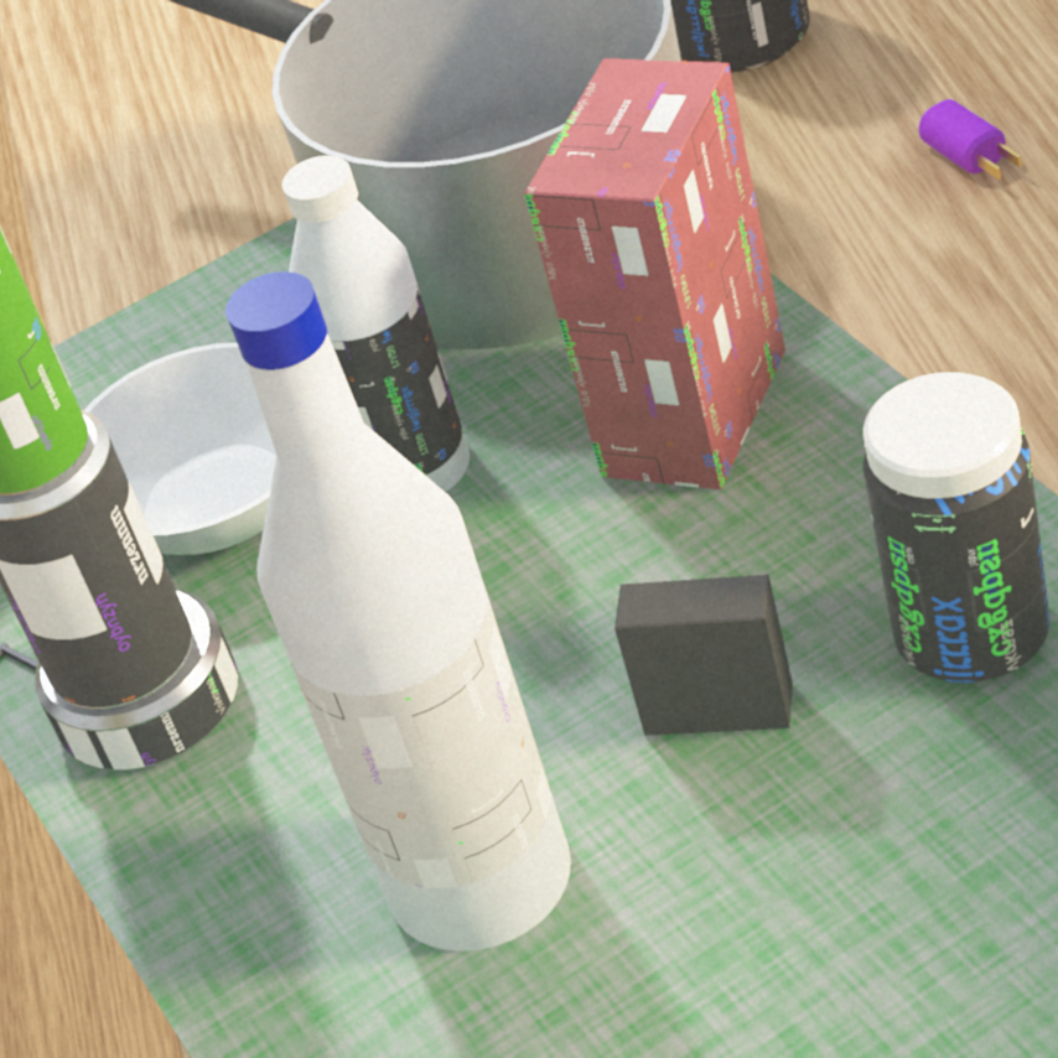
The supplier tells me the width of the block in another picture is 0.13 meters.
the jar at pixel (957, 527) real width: 0.063 meters.
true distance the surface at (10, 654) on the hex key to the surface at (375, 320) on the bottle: 0.234 meters.
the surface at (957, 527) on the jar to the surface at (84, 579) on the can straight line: 0.35 meters.
